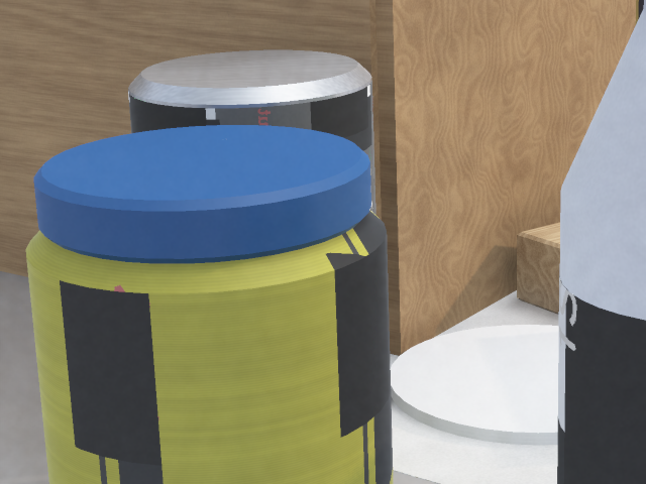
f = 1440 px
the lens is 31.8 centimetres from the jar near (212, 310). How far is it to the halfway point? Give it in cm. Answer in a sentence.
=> Going by the figure you gave, it's 15.9 centimetres.
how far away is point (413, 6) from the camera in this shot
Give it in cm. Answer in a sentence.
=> The depth is 47.6 centimetres.
